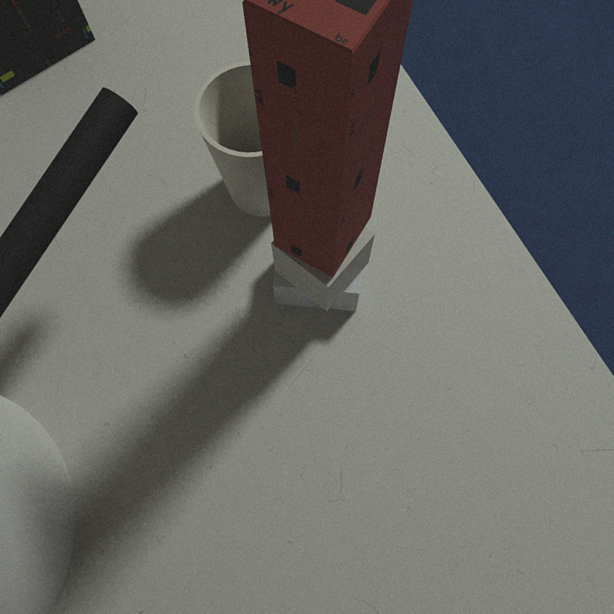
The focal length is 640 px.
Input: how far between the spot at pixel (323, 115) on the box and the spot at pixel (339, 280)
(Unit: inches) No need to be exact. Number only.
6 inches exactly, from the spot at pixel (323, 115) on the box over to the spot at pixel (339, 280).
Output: 6
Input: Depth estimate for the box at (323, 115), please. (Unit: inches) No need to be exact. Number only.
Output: 9
